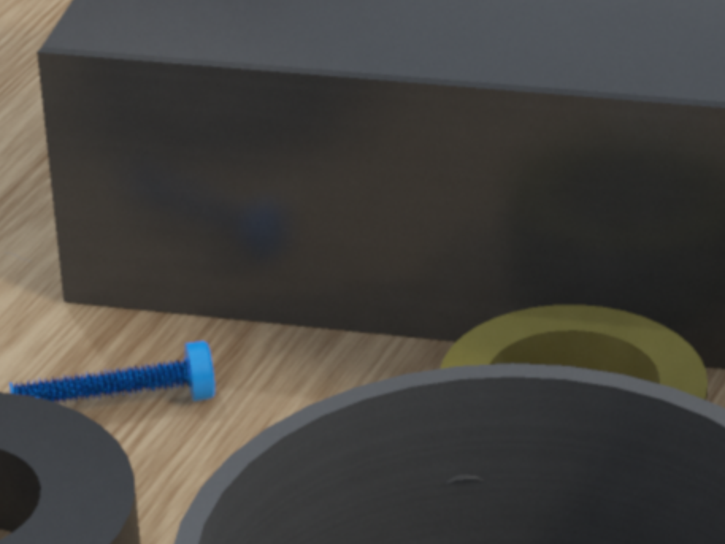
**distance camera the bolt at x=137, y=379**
0.532 m

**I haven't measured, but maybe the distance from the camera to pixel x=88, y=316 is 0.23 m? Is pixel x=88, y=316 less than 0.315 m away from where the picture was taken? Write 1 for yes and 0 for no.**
0

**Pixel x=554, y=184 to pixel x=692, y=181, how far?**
0.026 m

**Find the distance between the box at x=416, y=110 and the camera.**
0.524 m

